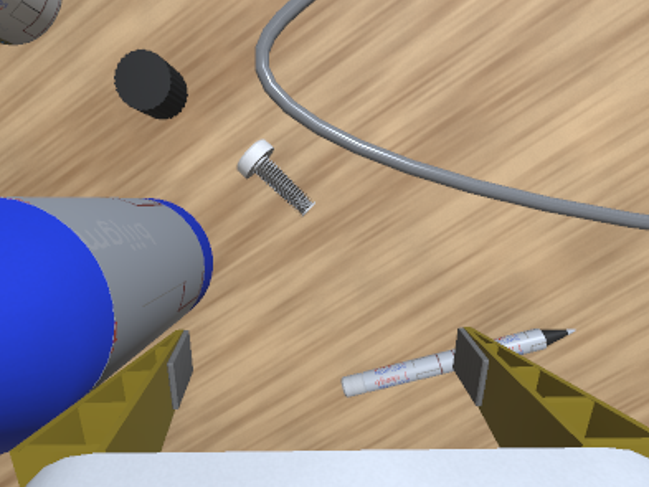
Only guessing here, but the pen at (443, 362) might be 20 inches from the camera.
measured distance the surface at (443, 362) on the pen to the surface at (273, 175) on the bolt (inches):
5
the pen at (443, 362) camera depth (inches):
8
